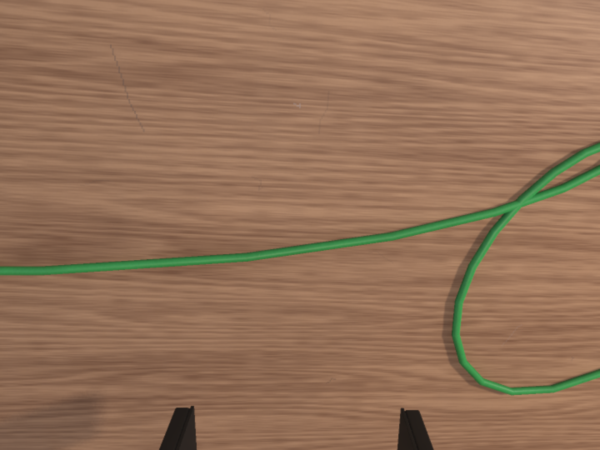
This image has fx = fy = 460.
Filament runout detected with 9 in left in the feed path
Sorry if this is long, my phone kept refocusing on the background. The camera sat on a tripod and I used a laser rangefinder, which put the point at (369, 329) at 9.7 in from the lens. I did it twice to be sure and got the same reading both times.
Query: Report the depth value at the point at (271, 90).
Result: 7.8 in
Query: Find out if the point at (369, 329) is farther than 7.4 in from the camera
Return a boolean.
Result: true
